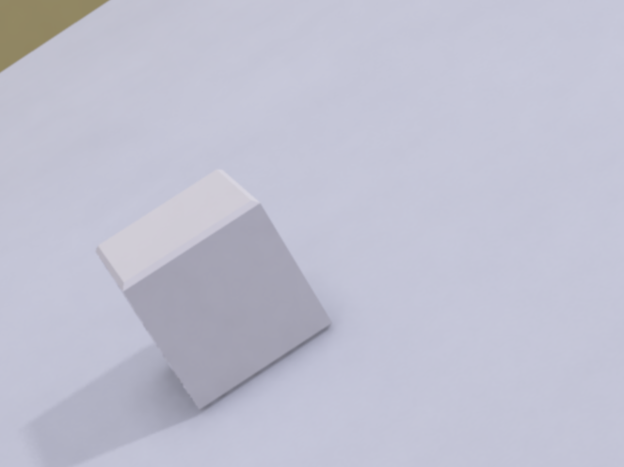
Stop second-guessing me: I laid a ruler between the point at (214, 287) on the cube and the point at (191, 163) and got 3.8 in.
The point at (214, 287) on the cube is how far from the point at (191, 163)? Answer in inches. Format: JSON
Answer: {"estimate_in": 3.8}
